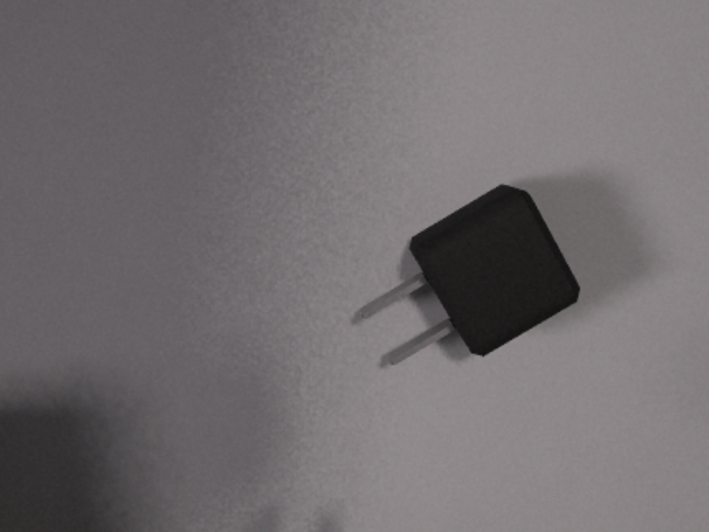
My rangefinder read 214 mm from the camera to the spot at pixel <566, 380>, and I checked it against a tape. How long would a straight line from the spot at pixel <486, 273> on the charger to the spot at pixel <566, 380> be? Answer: about 47 mm
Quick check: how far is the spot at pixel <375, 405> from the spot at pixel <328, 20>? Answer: about 93 mm
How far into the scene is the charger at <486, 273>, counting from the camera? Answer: about 186 mm
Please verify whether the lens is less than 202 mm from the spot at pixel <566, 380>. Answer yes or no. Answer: no
